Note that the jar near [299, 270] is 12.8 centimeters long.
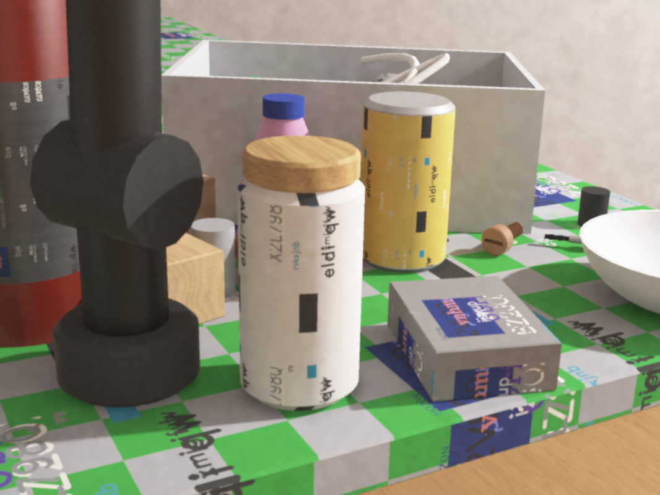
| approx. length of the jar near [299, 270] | 12.8 centimeters |
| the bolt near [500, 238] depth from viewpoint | 65 centimeters |
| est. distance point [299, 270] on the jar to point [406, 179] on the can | 19.1 centimeters |
